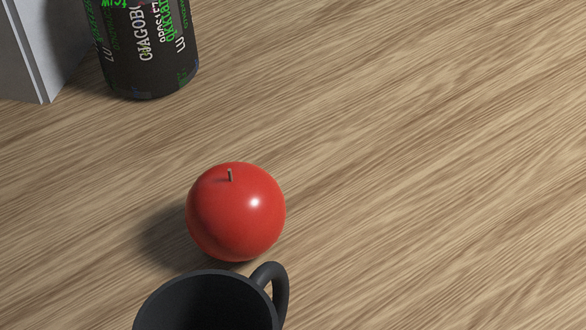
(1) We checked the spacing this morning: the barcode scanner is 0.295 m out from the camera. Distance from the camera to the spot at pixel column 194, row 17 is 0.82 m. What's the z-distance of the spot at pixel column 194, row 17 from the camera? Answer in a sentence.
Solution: The depth of the spot at pixel column 194, row 17 is 0.82 m.
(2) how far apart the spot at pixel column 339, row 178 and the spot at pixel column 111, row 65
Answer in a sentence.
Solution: The segment joining the spot at pixel column 339, row 178 and the spot at pixel column 111, row 65 has a length of 0.232 m.
